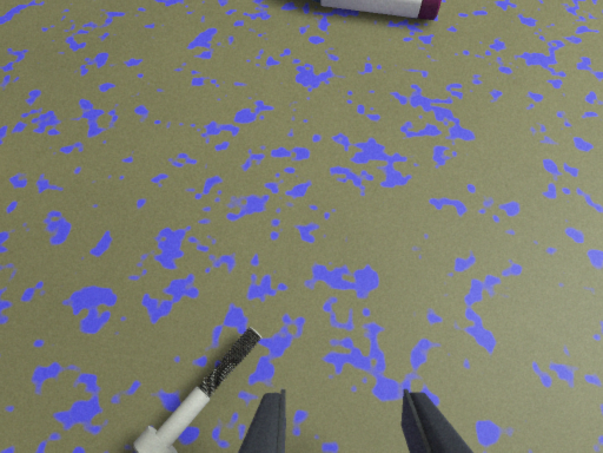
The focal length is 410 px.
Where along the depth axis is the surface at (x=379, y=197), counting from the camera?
16.7 centimeters
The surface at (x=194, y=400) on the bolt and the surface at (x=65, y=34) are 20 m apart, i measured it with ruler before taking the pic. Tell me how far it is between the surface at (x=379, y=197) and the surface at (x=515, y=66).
11.1 centimeters
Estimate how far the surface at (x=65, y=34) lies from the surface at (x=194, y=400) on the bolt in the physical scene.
It looks closer to 20.3 centimeters, so I'd double-check that 20 m.
